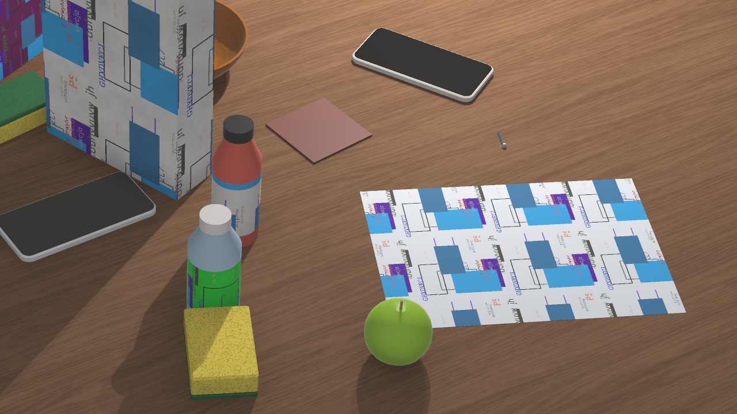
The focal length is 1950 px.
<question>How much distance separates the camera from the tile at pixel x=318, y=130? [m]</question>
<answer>~2.12 m</answer>
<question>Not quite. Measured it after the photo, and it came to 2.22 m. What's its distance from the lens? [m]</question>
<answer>2.22 m</answer>
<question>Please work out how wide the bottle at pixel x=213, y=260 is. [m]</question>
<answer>~0.05 m</answer>
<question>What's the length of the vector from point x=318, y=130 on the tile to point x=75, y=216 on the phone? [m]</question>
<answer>~0.31 m</answer>
